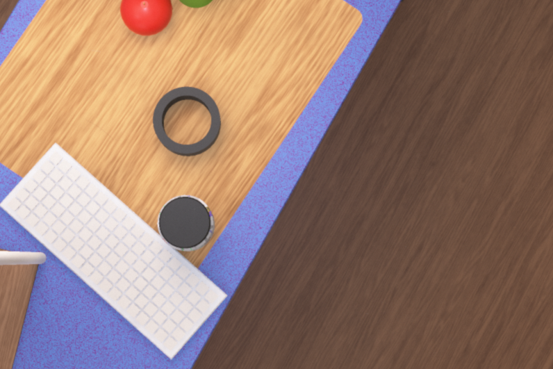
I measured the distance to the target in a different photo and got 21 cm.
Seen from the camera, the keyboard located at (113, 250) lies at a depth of 183 cm.
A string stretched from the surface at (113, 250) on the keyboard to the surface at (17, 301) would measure 17 cm.
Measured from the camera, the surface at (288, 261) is 267 cm away.
